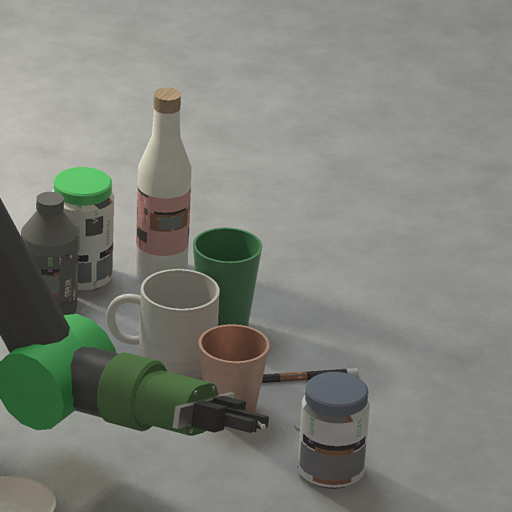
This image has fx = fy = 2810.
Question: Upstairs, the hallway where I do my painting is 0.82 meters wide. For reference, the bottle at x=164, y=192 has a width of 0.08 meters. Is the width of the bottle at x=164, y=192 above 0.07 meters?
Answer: yes

